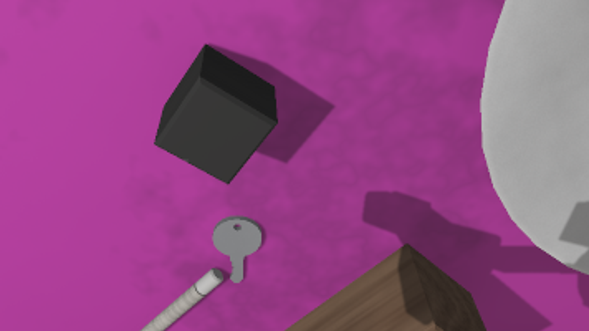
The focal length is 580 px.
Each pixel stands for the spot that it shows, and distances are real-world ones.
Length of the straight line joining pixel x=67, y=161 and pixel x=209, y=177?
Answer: 6.4 centimeters
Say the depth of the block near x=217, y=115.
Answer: 20.4 centimeters
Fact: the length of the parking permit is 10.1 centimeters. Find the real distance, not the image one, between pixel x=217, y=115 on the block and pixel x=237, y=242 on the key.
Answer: 9.2 centimeters
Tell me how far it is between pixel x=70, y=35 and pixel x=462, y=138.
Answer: 16.8 centimeters
